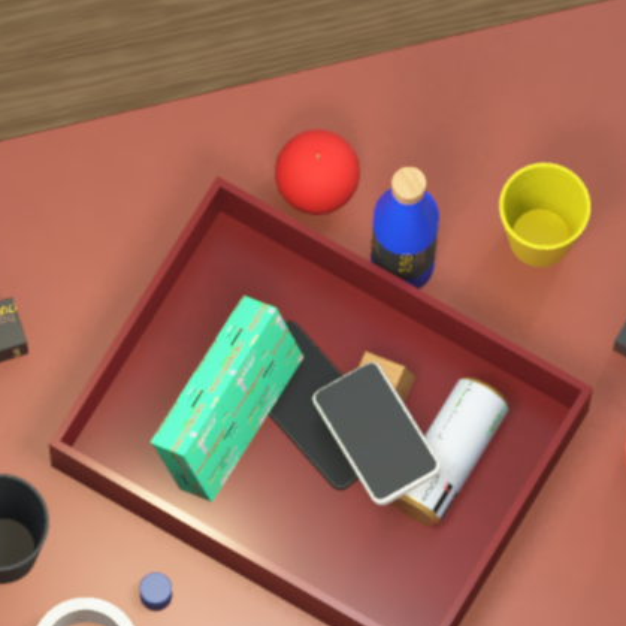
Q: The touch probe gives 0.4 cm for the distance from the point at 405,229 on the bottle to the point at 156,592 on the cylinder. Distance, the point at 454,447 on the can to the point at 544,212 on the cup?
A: 0.3 meters.
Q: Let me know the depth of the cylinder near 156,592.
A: 5.4 meters.
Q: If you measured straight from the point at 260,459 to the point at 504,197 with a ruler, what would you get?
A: 0.3 meters.
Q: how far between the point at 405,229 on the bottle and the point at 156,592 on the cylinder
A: That 0.4 cm doesn't fit this picture. I'd estimate 0.4 meters.
